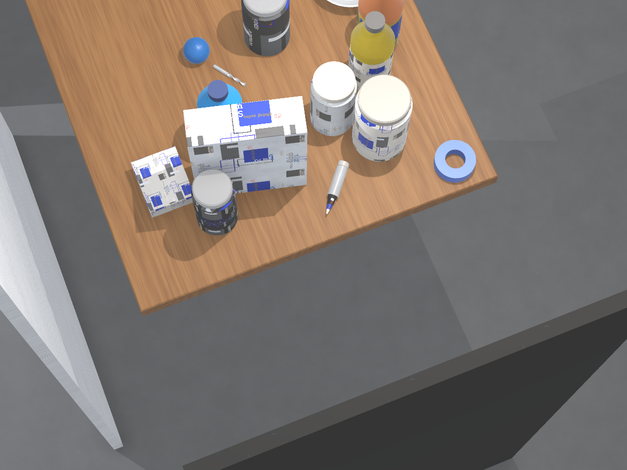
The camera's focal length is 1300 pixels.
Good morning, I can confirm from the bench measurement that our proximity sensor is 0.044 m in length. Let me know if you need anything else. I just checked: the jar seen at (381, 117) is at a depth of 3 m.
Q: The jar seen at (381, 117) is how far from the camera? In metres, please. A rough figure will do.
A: 3 m
